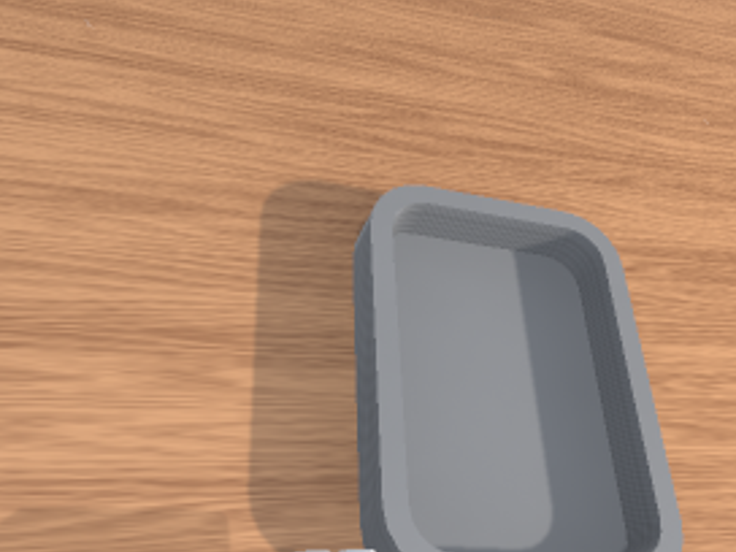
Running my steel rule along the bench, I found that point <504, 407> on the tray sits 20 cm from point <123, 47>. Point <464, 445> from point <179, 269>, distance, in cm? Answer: About 11.2 cm.
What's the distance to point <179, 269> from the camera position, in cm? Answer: About 27.4 cm.
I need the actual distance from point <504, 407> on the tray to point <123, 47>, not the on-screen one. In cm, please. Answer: 20 cm.
